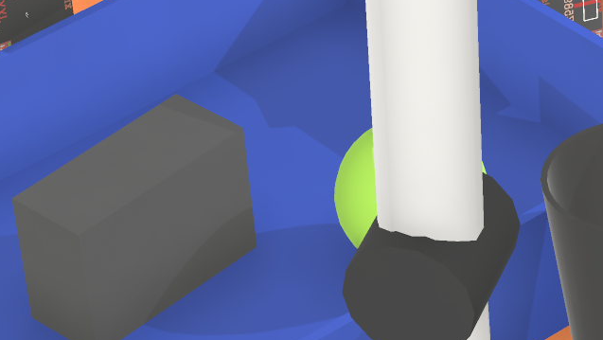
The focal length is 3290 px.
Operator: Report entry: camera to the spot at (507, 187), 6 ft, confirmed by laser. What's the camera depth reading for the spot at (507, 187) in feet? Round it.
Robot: No need to estimate: it's 6 ft.
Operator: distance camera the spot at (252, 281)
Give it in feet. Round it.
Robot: It's 6 ft away.
